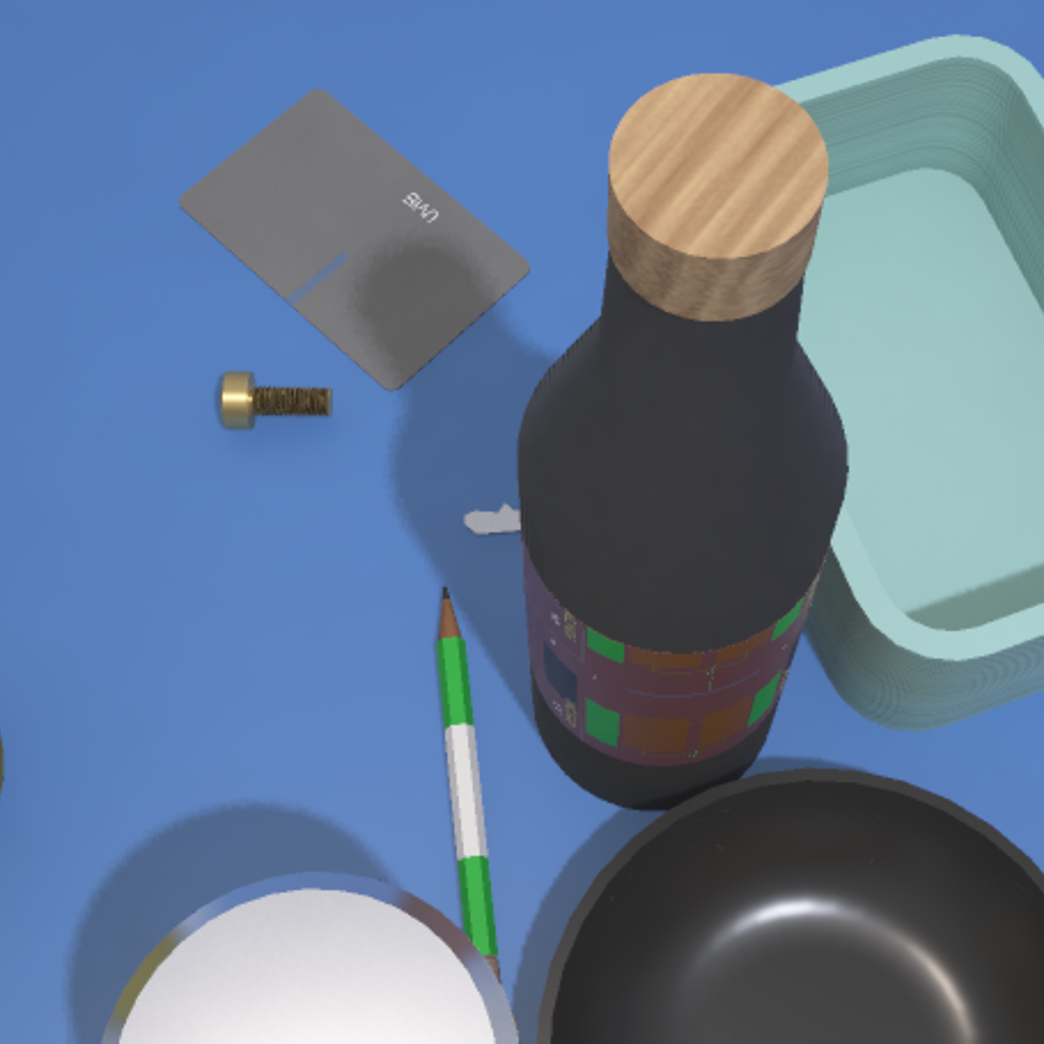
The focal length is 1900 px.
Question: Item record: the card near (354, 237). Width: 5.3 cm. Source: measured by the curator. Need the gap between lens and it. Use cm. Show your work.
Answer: Actual span ≈ 5.3 cm (as stated)
Opposite edges: (292, 304), (414, 167)
Span in pixels = √((414 − 292)² + (304 − 167)²) = 183 px
Depth = focal length × actual span ÷ span in pixels = 1900 × 5.3 ÷ 183 = 55.0 cm
